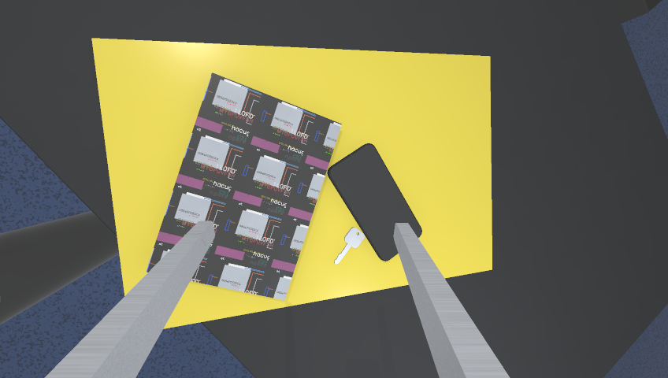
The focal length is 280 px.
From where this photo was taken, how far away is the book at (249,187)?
About 30.9cm

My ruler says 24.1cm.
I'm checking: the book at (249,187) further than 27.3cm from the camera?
No

